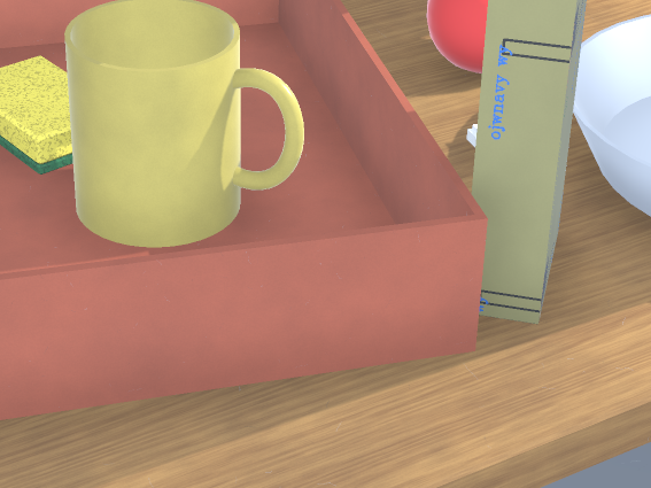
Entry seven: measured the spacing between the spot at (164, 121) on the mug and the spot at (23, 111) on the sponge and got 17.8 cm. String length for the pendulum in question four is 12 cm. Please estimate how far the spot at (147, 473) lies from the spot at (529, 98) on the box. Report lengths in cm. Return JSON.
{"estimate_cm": 29.6}
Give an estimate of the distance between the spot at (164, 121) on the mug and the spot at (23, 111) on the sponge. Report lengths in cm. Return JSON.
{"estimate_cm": 17.8}
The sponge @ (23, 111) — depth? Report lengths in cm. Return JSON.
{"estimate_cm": 111.7}
